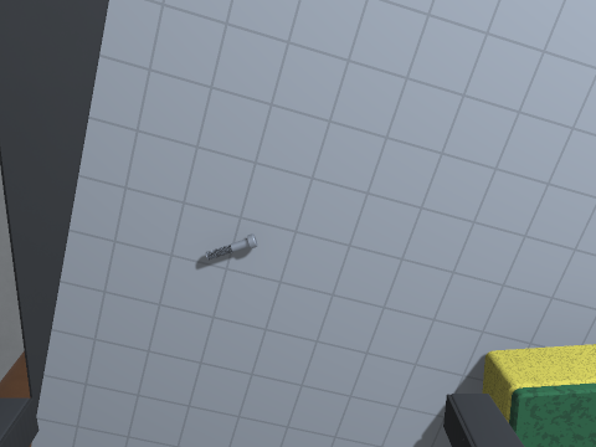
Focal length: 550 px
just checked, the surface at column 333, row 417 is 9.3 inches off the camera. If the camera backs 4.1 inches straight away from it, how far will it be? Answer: 13.4 inches
